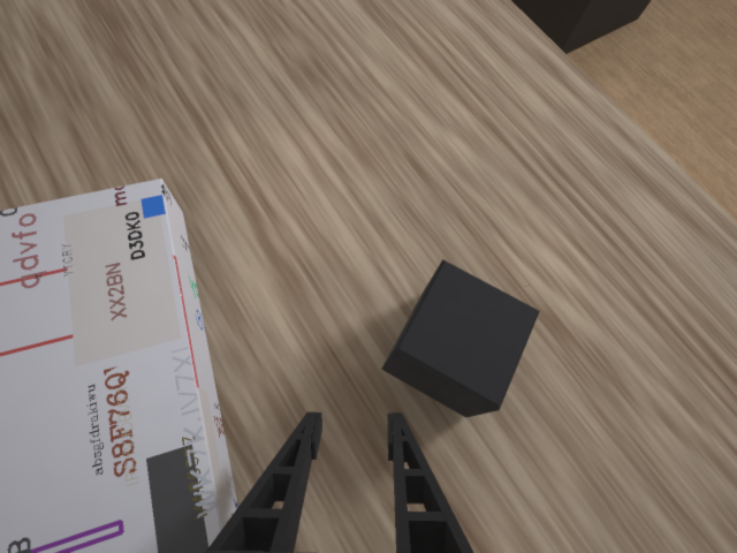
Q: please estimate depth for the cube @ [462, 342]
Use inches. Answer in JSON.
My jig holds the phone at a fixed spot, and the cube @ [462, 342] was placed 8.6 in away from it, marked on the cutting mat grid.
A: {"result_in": 8.6}
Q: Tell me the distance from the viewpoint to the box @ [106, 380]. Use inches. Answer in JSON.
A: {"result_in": 8.4}
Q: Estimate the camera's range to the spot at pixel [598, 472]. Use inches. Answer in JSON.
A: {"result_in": 10.1}
